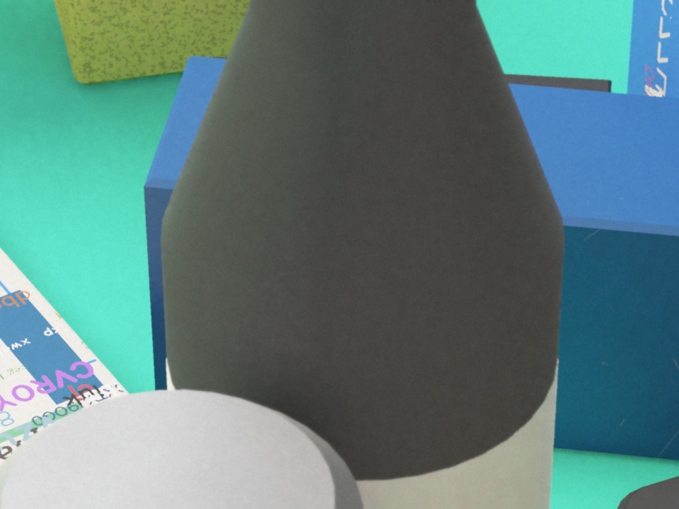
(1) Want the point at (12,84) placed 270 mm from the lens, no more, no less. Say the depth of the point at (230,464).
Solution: 397 mm
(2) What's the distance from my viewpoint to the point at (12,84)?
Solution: 703 mm
